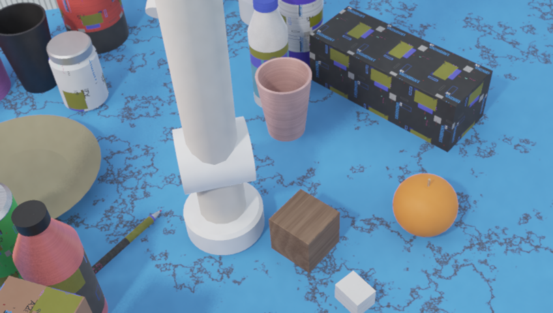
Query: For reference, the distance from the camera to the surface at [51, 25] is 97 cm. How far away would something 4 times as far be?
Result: 388 cm
